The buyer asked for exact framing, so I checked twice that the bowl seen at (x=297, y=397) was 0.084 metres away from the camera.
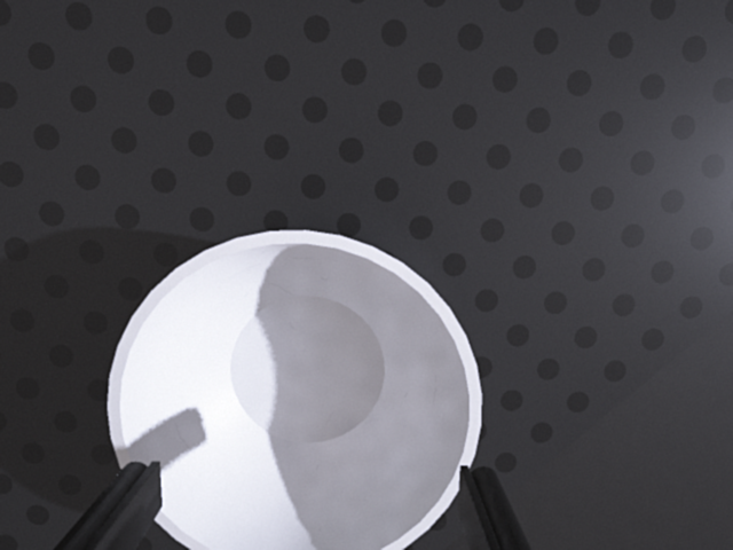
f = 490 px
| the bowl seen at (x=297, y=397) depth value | 0.084 metres |
